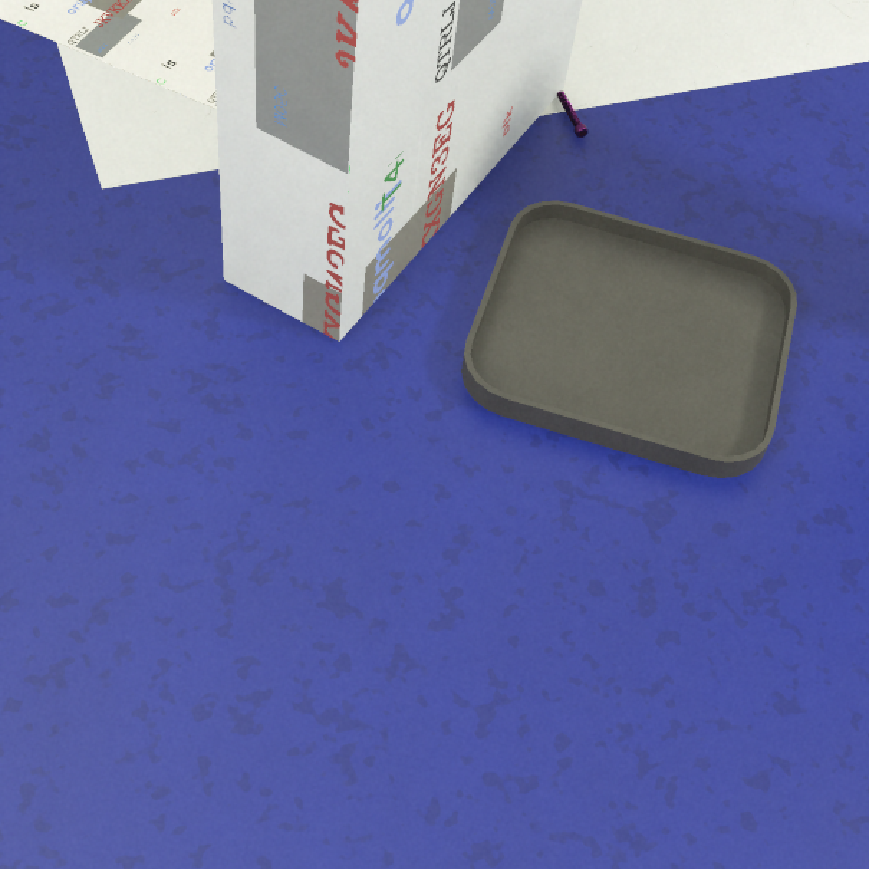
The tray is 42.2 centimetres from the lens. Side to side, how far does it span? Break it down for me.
Distance ≈ 42.2 cm (given)
Endpoints: (485, 293), (782, 381)
Apparent size = √((782 - 485)² + (381 - 293)²) = 310 px
Focal length ≈ 1400 px
Actual size = distance × apparent size / focal length = 42.2 × 310 / 1400 = 9.3 cm
